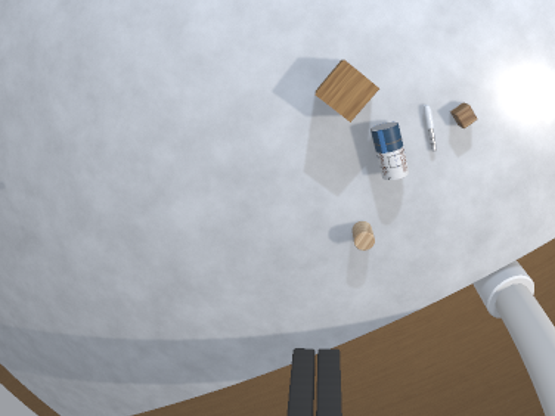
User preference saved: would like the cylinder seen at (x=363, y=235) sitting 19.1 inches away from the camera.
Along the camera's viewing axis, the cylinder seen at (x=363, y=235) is 16.1 inches out.
